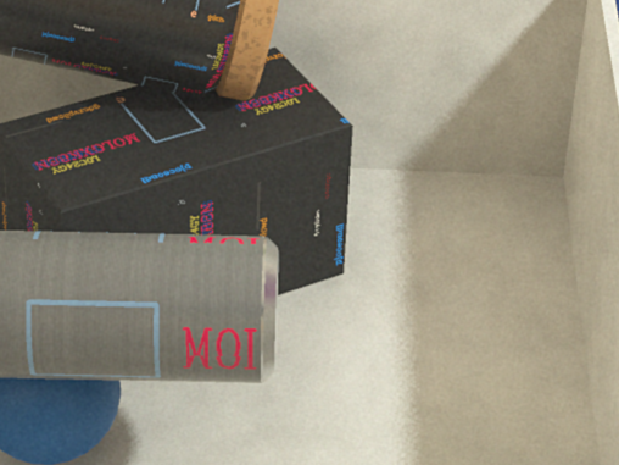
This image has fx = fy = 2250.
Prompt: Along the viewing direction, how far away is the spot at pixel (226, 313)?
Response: 788mm

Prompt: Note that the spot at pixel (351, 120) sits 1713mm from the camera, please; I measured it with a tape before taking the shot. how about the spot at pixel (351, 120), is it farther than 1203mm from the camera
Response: Yes

